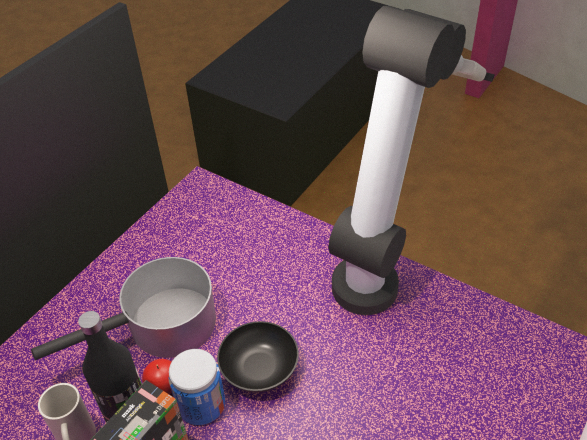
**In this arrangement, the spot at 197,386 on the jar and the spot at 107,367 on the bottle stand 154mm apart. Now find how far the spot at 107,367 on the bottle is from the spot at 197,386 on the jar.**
It's 154mm.

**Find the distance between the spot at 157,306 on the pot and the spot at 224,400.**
I get 262mm.

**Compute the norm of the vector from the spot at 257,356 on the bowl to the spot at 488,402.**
I get 422mm.

